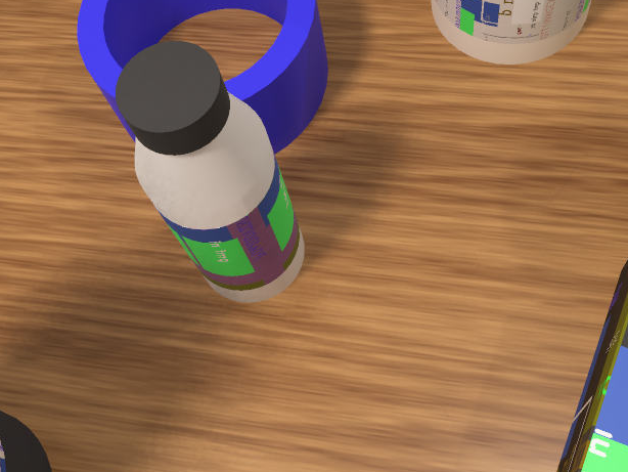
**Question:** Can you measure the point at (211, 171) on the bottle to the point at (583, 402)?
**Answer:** 15 cm.

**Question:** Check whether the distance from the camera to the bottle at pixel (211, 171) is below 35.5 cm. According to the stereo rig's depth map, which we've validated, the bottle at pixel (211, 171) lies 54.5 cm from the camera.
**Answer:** No.

